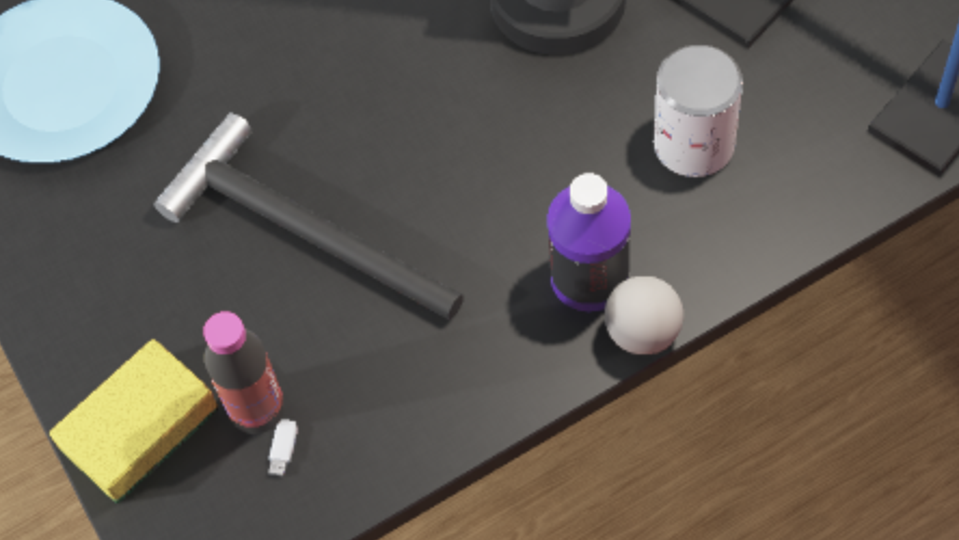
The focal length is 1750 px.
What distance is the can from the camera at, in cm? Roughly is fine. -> About 150 centimeters.
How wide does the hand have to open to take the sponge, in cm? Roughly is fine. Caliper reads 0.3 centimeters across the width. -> It looks closer to 8 centimeters, so I'd double-check that 0.3 centimeters.
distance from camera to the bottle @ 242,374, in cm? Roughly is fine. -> 138 centimeters, roughly.
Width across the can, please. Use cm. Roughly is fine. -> 7 centimeters wide.
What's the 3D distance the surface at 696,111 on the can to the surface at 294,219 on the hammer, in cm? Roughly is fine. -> It comes to 37 centimeters.
